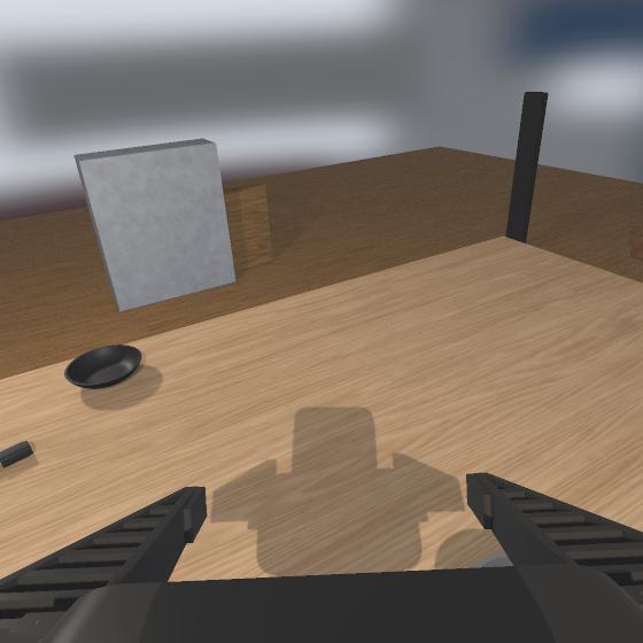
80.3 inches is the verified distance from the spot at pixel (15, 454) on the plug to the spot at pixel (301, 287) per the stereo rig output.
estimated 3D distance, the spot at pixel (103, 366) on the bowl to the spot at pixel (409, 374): 15 inches
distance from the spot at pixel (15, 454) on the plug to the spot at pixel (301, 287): 80.3 inches
